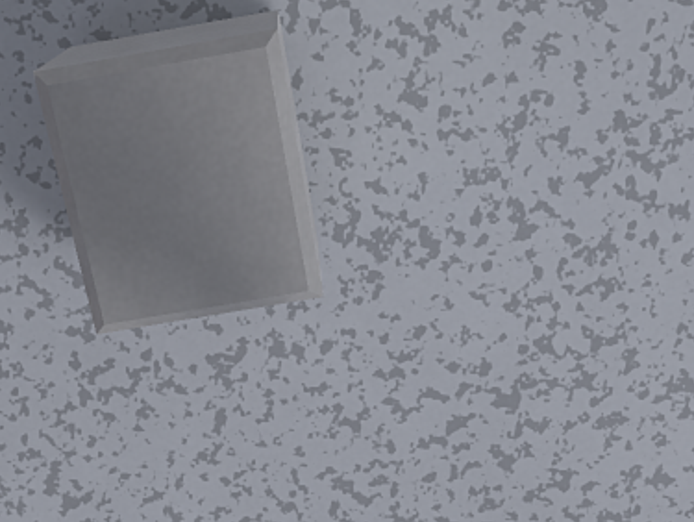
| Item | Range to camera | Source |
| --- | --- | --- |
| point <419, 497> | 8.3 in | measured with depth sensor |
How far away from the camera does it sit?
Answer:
8.3 in
